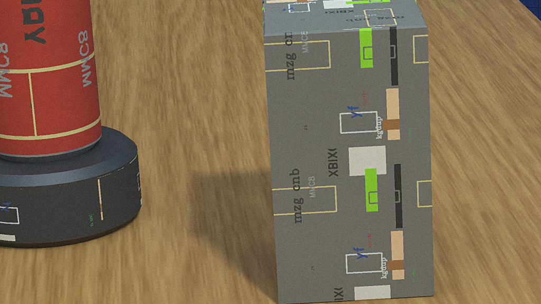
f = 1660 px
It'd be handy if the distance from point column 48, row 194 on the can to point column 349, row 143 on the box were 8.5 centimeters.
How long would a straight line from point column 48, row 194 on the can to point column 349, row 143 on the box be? approx. 15.7 centimeters
